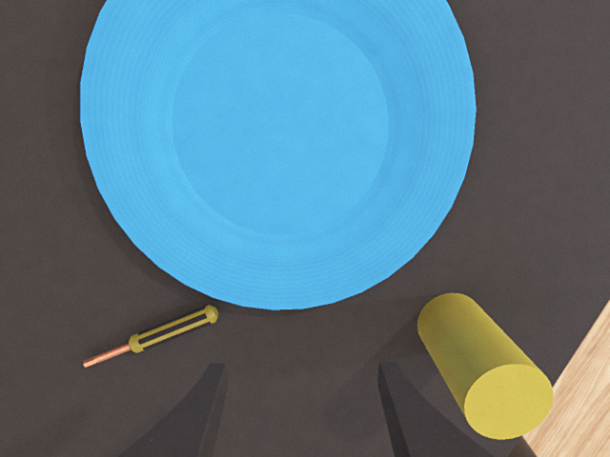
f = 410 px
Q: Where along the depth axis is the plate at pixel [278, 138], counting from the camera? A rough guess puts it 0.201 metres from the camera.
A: about 0.261 metres
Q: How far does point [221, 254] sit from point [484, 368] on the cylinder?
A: about 0.172 metres
